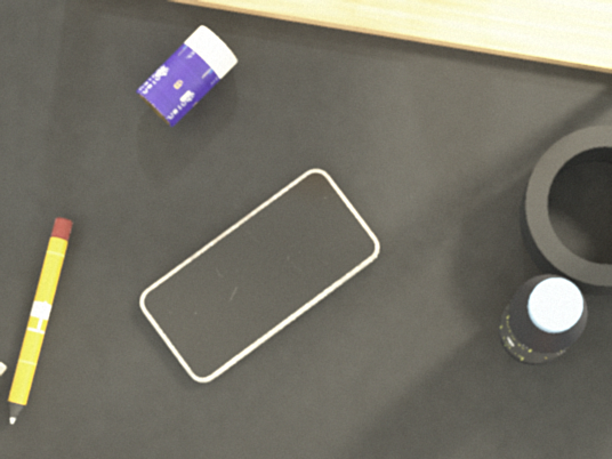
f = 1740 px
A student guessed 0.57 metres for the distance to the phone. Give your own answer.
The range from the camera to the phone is 1.133 metres.
